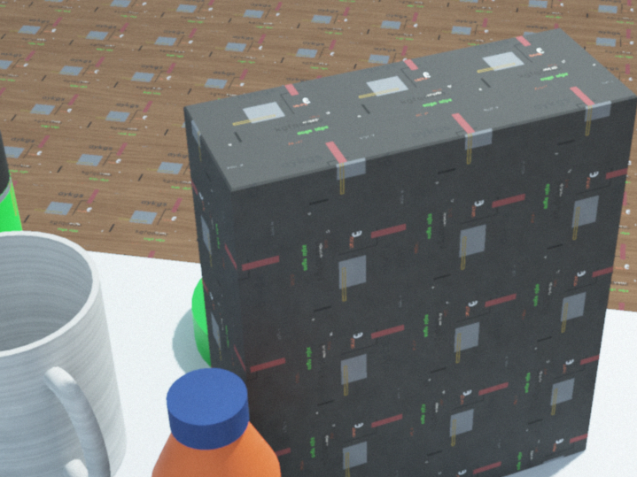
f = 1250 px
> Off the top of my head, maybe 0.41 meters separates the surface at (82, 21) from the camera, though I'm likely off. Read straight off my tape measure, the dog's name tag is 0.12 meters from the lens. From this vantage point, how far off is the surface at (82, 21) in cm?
Roughly 281.9 centimeters from the viewpoint.
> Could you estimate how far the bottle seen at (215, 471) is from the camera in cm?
Depth: 46.5 centimeters.
